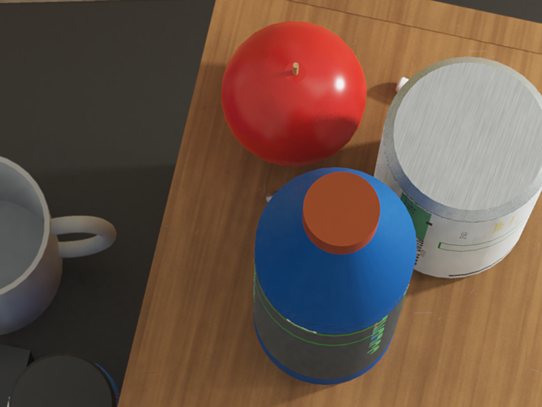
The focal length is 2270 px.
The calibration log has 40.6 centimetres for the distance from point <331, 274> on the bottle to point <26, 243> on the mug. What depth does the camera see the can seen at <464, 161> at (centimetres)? 71.9 centimetres.
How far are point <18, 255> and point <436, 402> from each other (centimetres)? 32.8 centimetres.
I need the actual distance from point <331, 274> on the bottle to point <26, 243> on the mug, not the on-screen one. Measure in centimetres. 40.6 centimetres.
